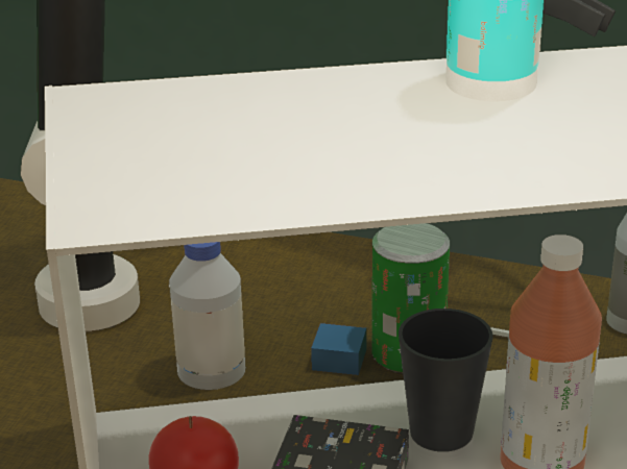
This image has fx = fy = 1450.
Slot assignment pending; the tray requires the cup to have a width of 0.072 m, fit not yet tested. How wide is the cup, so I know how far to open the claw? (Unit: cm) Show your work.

Distance from the camera ~ 114.4 cm
Edges: (403, 371), (482, 387)
Apparent size = sqrt((482 - 403)**2 + (387 - 371)**2) = 81 px
Physical size = distance from the camera * apparent size / focal length = 114.4 * 81 / 1450 = 6.4 cm
